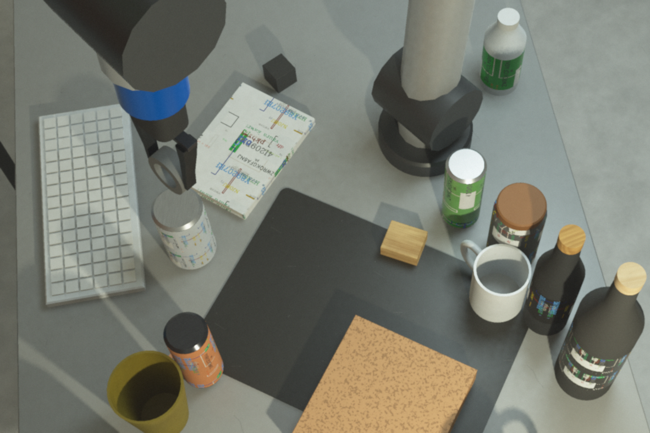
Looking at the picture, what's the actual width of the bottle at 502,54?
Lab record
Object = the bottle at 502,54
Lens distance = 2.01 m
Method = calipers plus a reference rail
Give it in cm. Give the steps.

Distance from the camera ~ 201.0 cm (given)
Opposite edges: (482, 48), (523, 55)
Size in the image = sqrt((523 - 482)**2 + (55 - 48)**2) = 42 px
Focal length ~ 1040 px
True size = distance from the camera * size in the image / focal length = 201.0 * 42 / 1040 = 8.1 cm
